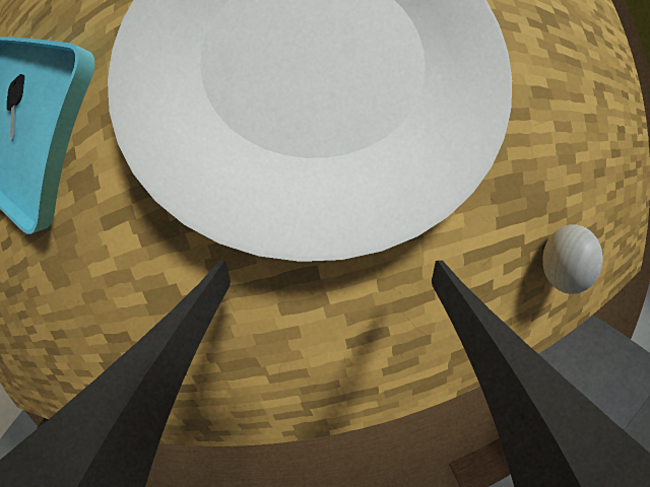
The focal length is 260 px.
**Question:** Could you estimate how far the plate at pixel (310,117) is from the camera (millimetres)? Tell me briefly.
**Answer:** It's about 114 millimetres away.

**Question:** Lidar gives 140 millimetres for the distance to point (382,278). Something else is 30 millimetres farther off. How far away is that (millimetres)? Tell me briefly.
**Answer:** Going by the figure you gave, it's 170 millimetres.

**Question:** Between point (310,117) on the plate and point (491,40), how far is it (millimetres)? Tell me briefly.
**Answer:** Straight line: 107 millimetres.

